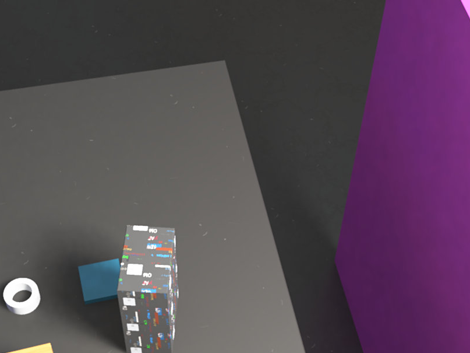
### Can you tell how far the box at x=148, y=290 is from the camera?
Approximately 114.9 centimetres

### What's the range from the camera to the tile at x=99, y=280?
Approximately 134.5 centimetres

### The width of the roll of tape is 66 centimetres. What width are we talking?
About 4.6 centimetres, going by the photo. Is 66 centimetres a typo?

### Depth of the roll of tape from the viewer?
Approximately 133.9 centimetres

